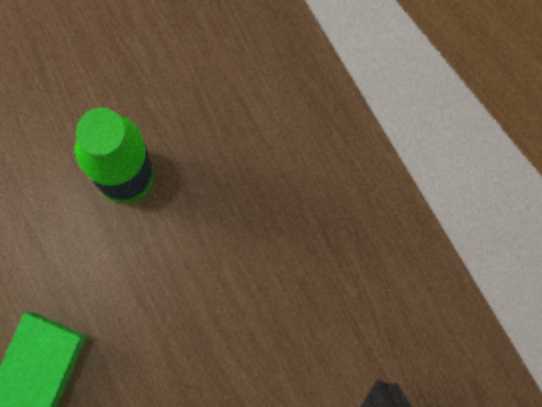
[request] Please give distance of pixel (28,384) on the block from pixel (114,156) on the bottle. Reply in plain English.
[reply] Taking depth into account, pixel (28,384) on the block and pixel (114,156) on the bottle are 0.181 m apart.
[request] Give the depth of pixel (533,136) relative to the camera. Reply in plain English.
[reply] The distance from the camera to pixel (533,136) is 1.294 m.
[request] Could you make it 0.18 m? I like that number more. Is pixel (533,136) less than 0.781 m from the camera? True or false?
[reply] false
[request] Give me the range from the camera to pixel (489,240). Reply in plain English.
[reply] The distance from the camera to pixel (489,240) is 0.451 m.
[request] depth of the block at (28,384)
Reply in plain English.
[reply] The block at (28,384) is at a depth of 0.357 m.
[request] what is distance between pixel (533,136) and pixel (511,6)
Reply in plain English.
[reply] Going straight from pixel (533,136) to pixel (511,6) covers 0.298 m.
